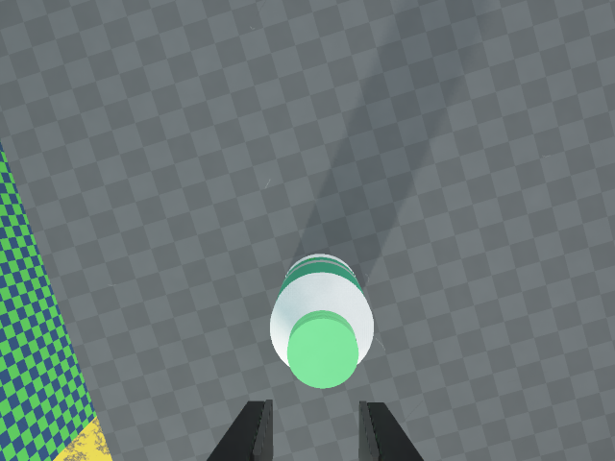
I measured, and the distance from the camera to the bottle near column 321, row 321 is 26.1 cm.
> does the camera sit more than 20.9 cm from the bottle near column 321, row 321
yep
